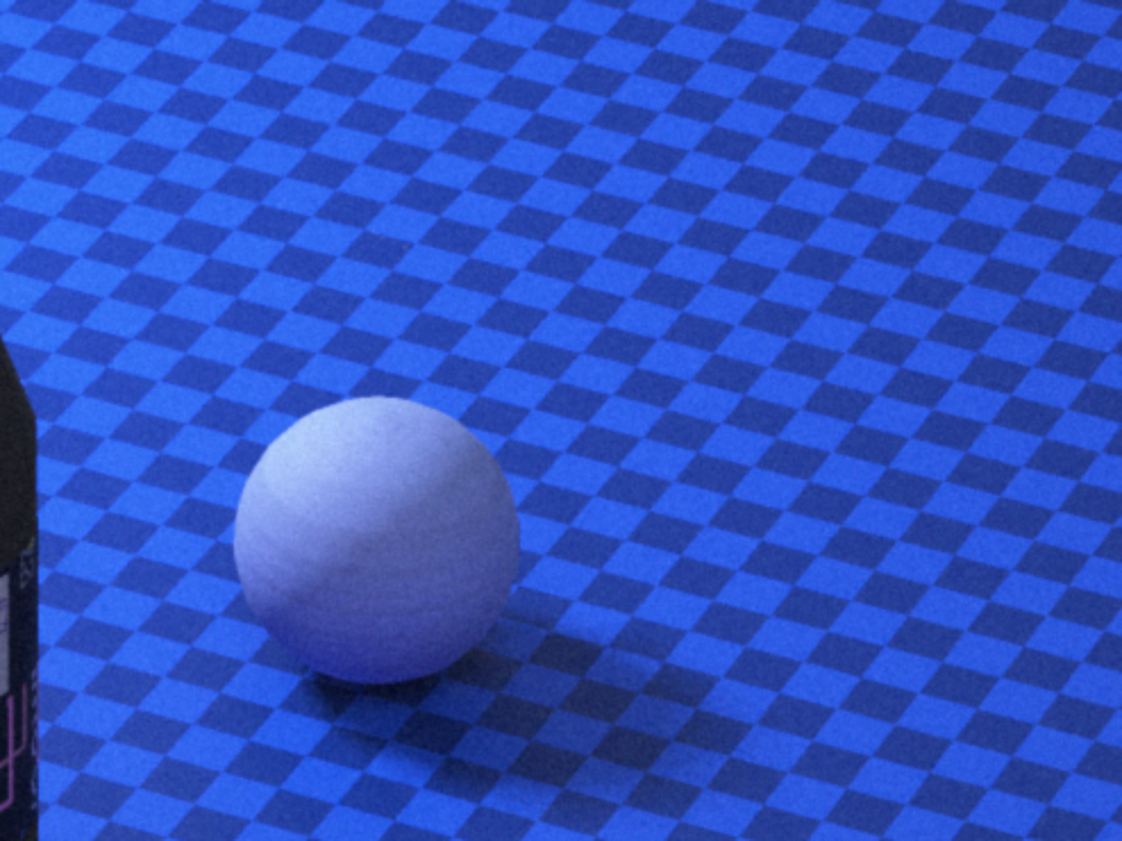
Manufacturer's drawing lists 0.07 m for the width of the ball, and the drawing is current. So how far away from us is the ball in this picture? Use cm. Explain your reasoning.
Real size ≈ 7.0 cm (given)
Opposite edges: (235, 540), (518, 540)
Size in pixels = 518 − 235 = 283 px
Focal length ≈ 8940 px
Depth = focal length × real size ÷ size in pixels = 8940 × 7.0 ÷ 283 = 221.1 cm
